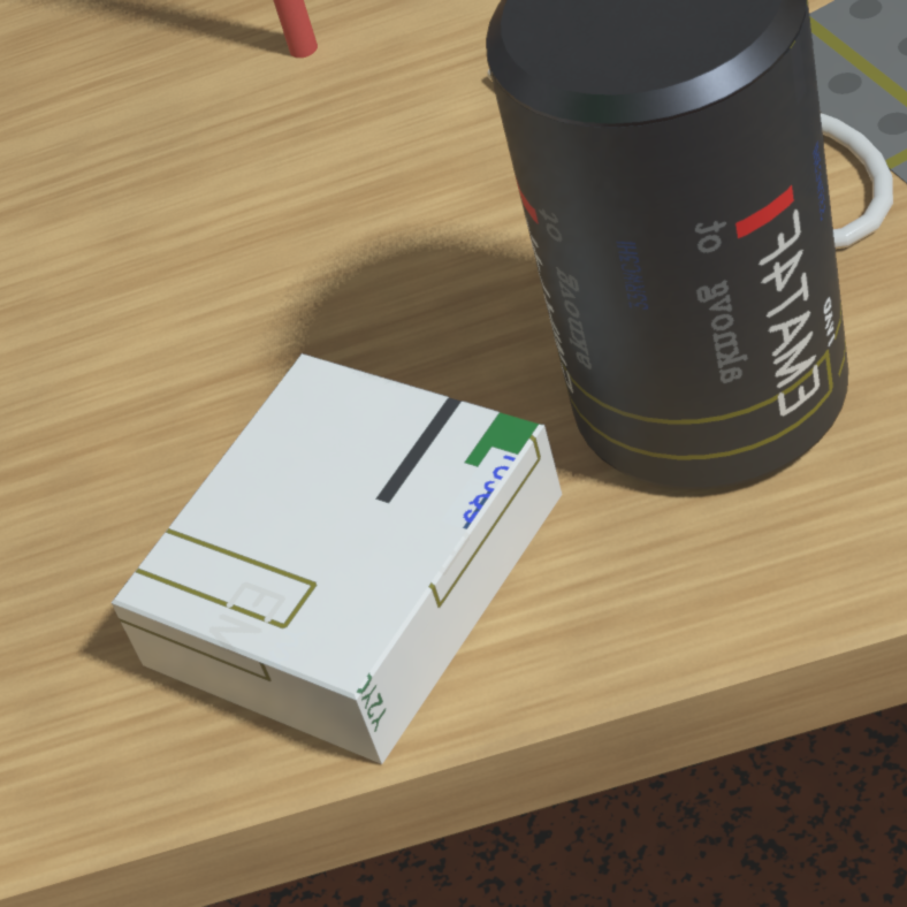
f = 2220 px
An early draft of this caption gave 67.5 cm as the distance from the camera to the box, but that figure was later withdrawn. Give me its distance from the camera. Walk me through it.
Physical span ~ 7.4 cm
Edge pixels: (218, 462), (470, 630)
Span in pixels = sqrt((470 - 218)**2 + (630 - 462)**2) = 303 px
Distance = focal length * physical span / span in pixels = 2220 * 7.4 / 303 = 54.2 cm
